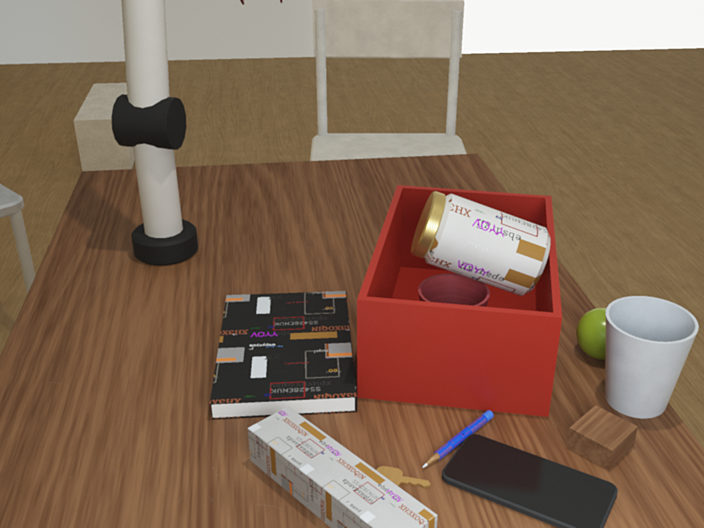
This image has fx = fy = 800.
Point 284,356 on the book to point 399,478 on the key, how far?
Roughly 8.3 inches in a straight line.

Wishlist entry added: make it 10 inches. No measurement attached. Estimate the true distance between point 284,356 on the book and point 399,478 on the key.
roughly 8.3 inches

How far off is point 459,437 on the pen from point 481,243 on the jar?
8.2 inches or so.

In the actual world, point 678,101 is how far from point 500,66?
approx 44.3 inches

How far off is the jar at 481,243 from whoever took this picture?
Depth: 33.7 inches.

